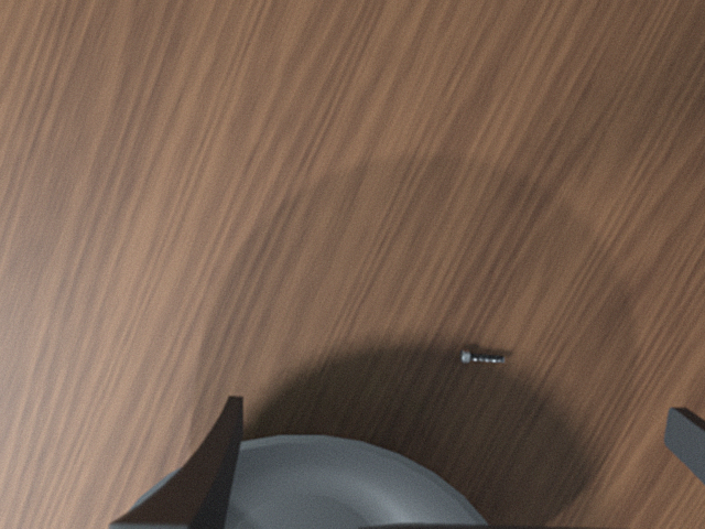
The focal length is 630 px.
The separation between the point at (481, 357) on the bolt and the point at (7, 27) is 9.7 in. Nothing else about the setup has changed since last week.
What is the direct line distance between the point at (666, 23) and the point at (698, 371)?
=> 6.1 in
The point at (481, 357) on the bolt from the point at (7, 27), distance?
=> 9.7 in
